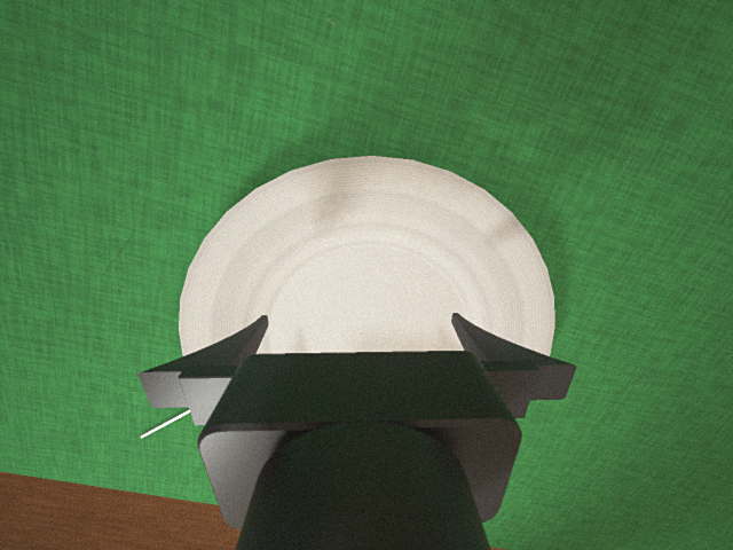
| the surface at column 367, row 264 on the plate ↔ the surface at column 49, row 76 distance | 20 centimetres |
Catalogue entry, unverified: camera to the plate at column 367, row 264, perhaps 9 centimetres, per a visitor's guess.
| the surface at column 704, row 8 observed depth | 14 centimetres |
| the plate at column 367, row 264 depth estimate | 18 centimetres |
